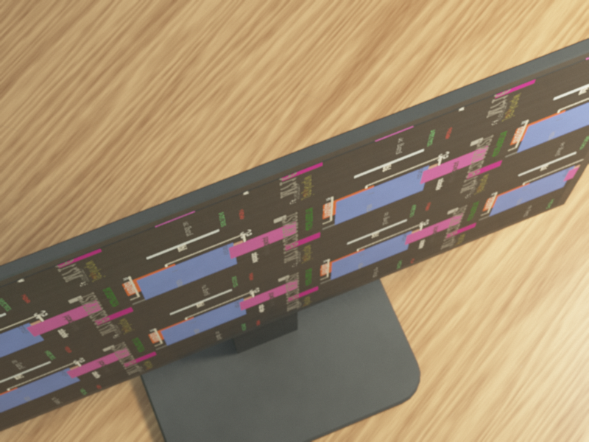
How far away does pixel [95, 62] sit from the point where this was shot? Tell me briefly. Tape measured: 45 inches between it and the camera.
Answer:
45 inches from the camera.
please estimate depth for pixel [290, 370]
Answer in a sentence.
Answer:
The camera is 40.9 inches from pixel [290, 370].
